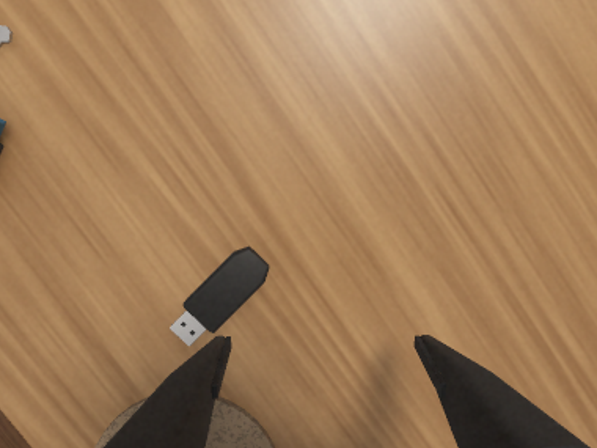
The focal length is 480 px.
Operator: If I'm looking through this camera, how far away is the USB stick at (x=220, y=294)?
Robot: The depth is 20.5 cm.
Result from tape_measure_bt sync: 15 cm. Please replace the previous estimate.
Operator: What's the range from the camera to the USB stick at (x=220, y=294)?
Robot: That's 15 cm.
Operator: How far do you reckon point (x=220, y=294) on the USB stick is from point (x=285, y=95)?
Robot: I get 6.5 cm.
